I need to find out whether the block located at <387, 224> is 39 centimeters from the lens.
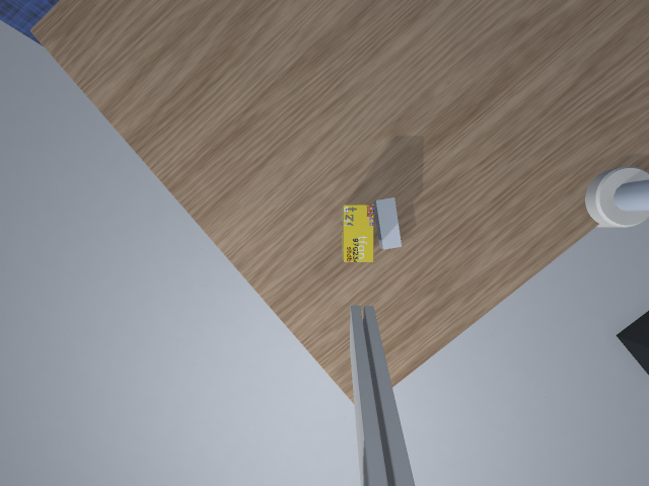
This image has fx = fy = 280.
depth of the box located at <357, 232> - 36 centimeters.
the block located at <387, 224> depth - 41 centimeters.
